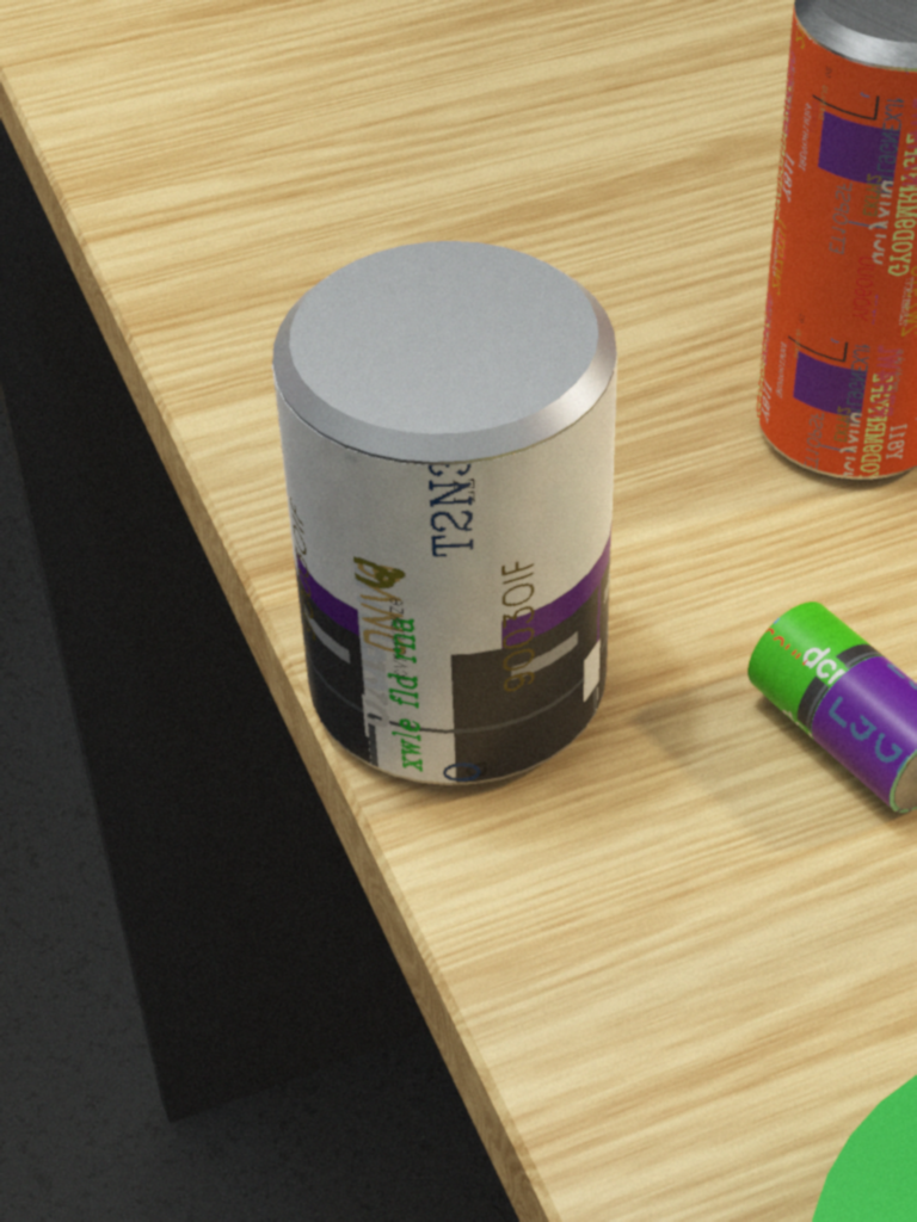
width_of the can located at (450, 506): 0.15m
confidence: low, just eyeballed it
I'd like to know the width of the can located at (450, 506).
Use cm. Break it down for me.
Distance ≈ 48.3 cm
Endpoints: (289, 513), (611, 513)
Size in the image = 611 - 289 = 322 px
Focal length ≈ 2170 px
Real size = distance × size in the image / focal length = 48.3 × 322 / 2170 = 7.2 cm
